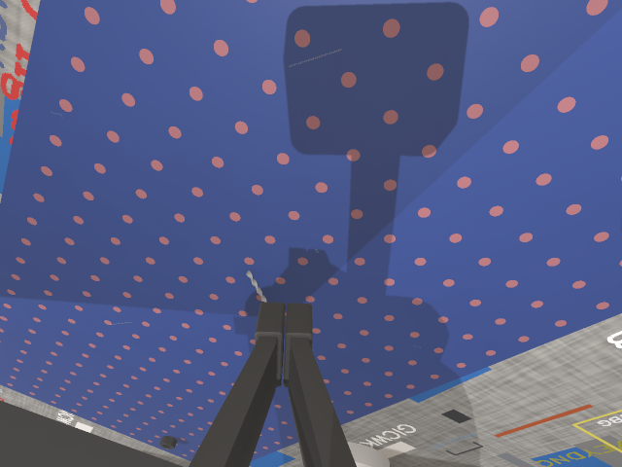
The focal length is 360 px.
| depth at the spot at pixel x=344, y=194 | 184 millimeters. |
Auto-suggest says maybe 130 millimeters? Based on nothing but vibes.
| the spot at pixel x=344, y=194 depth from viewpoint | 184 millimeters. |
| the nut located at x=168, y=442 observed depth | 426 millimeters. |
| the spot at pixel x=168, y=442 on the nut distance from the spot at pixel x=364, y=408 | 255 millimeters. |
